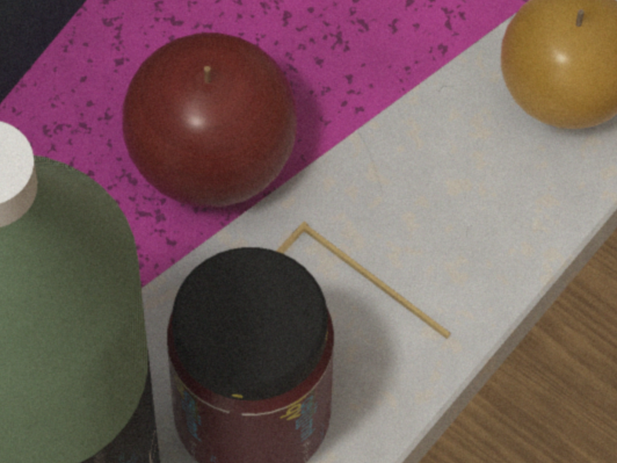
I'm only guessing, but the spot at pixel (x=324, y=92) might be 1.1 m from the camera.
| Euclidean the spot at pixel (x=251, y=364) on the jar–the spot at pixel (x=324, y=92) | 0.201 m |
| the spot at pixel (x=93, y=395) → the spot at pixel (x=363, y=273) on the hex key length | 0.264 m |
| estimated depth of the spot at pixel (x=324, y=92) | 1.24 m |
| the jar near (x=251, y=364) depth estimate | 1.075 m |
